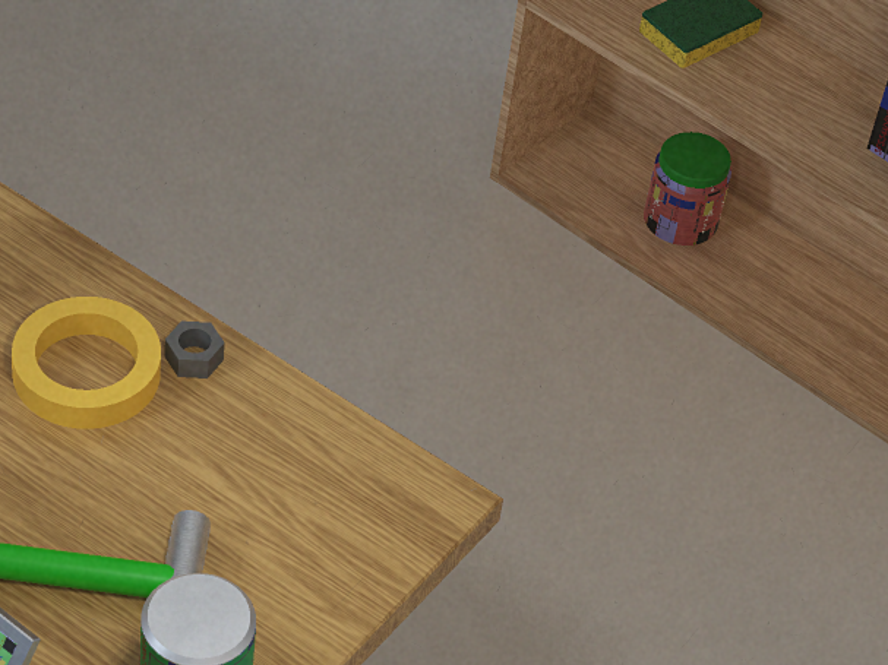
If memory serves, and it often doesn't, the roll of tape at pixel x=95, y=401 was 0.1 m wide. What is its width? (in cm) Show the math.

Depth ≈ 192.3 cm
Edges: (12, 363), (160, 363)
Span in the image = 160 - 12 = 148 px
Focal length ≈ 2610 px
Actual span = depth * span in the image / focal length = 192.3 * 148 / 2610 = 10.9 cm
